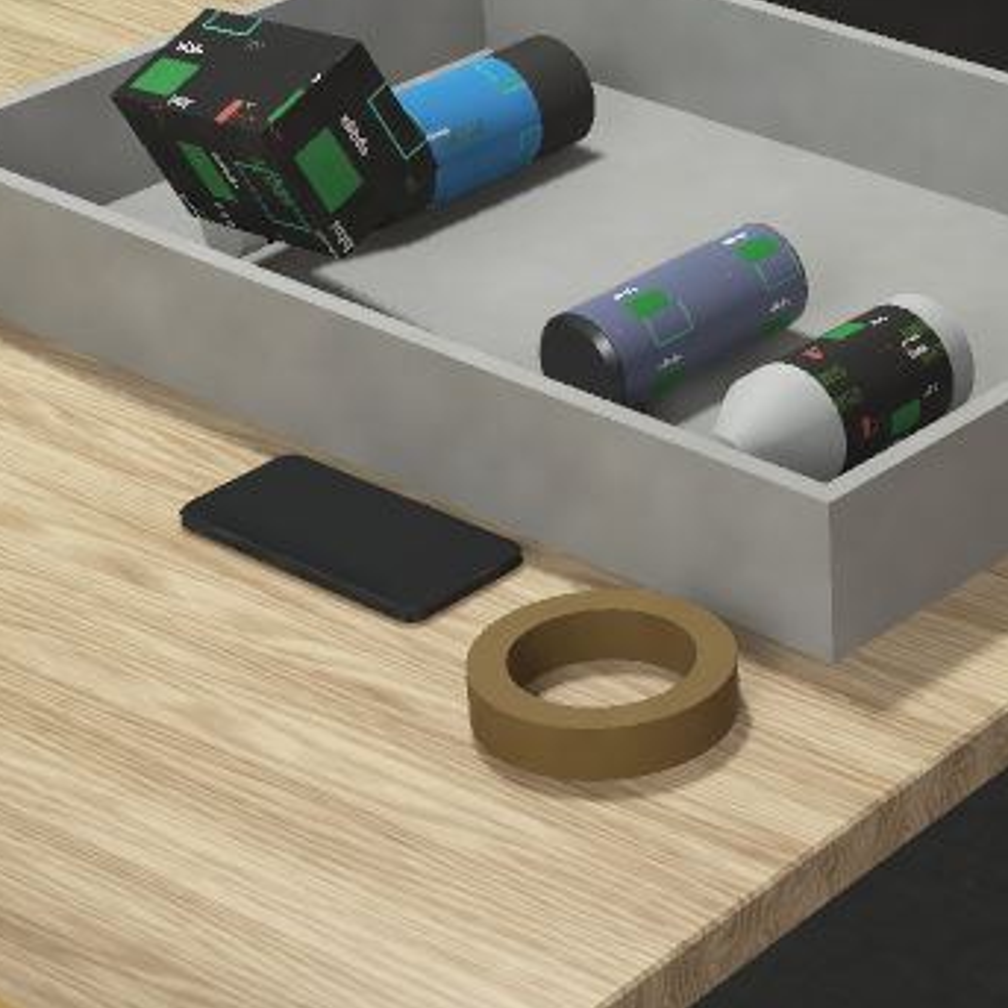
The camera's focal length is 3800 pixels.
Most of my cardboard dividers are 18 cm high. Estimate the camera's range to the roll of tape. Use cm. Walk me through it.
Physical size: about 10.5 cm
Edge pixels: (468, 686), (736, 686)
Size in the image = 736 - 468 = 268 px
Distance from the camera = focal length * physical size / size in the image = 3800 * 10.5 / 268 = 148.9 cm
